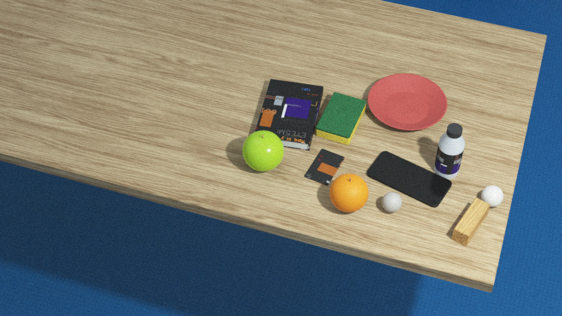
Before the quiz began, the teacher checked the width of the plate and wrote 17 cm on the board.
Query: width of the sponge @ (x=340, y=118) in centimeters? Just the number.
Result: 8
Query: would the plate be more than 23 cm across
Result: no
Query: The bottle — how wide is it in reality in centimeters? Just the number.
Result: 5
